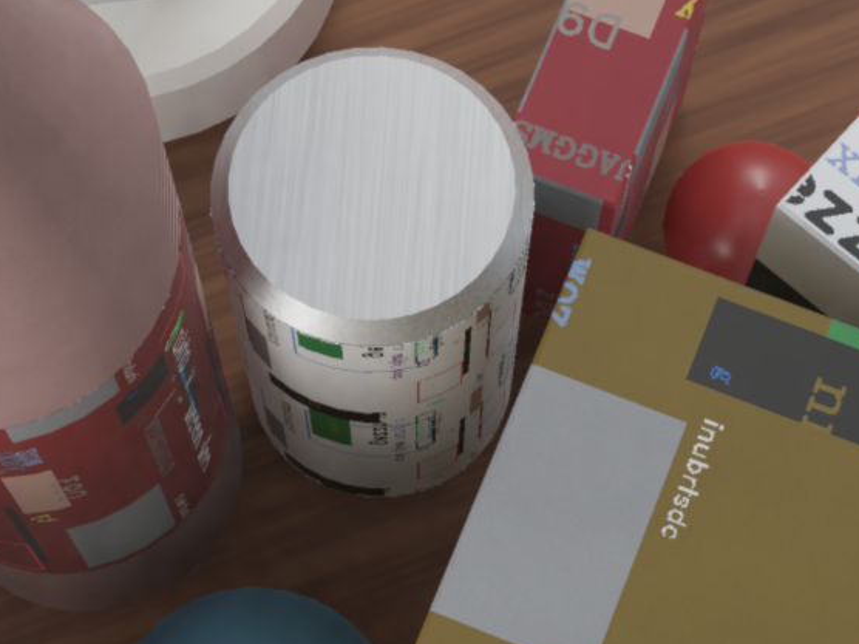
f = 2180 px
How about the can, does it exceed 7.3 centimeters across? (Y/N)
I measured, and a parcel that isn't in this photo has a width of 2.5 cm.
N
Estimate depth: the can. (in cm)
43.4
